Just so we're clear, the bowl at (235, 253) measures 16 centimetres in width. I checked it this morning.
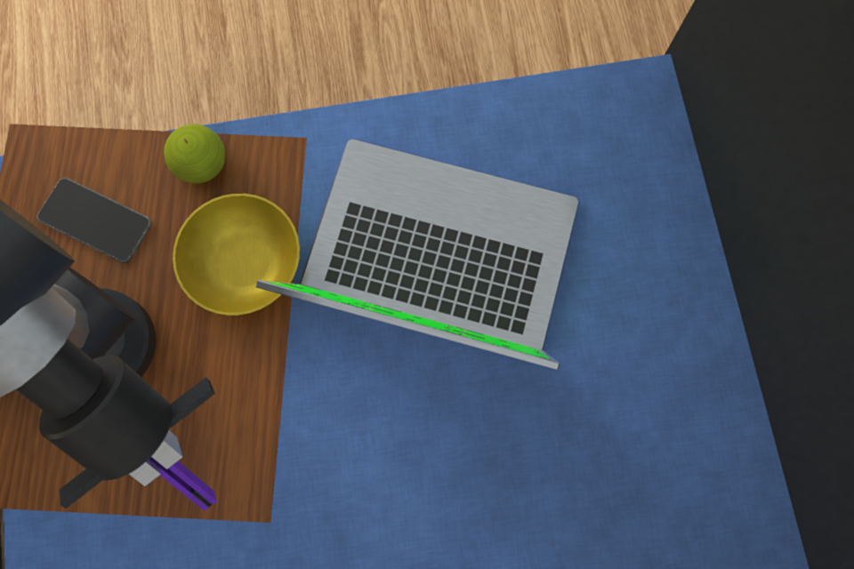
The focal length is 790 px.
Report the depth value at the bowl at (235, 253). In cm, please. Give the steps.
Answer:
Physical size ~ 16.0 cm (your figure)
Opposite edges: (173, 254), (299, 254)
Size in pixels = 299 - 173 = 126 px
Depth = focal length * physical size / size in pixels = 790 * 16.0 / 126 = 100.3 cm
